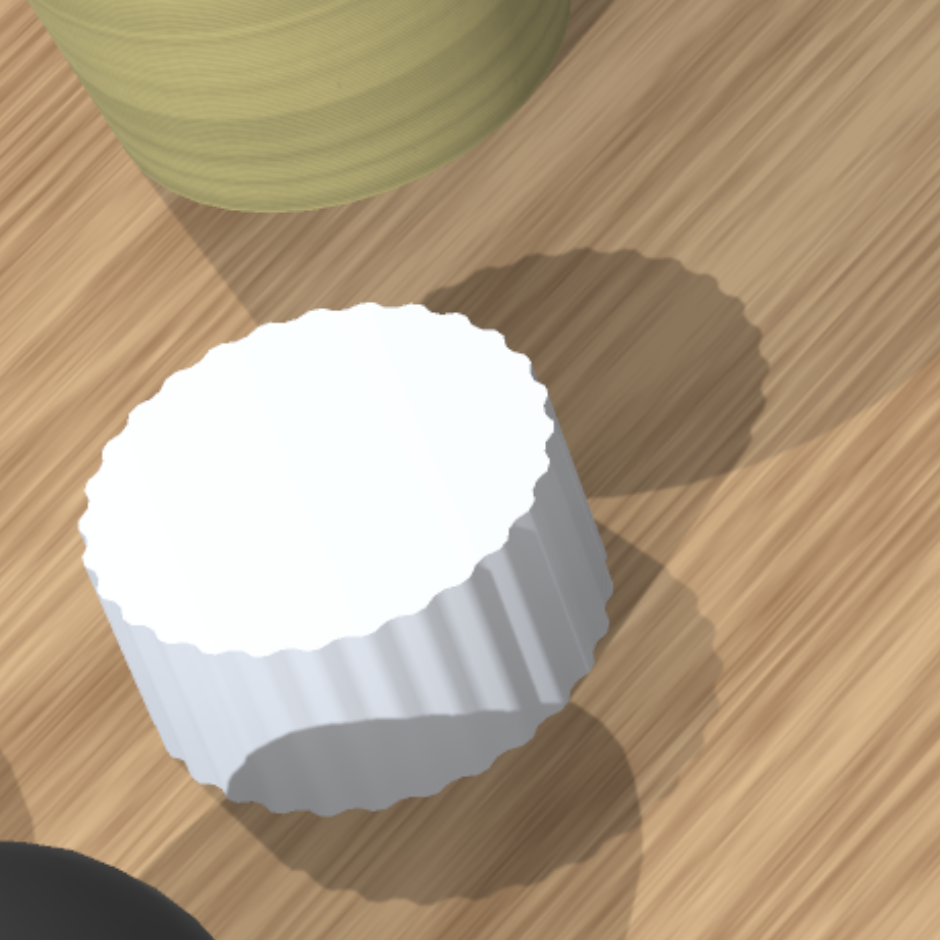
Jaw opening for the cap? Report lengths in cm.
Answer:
4.8
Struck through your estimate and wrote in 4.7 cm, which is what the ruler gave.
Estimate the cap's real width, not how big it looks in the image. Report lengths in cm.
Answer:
4.7
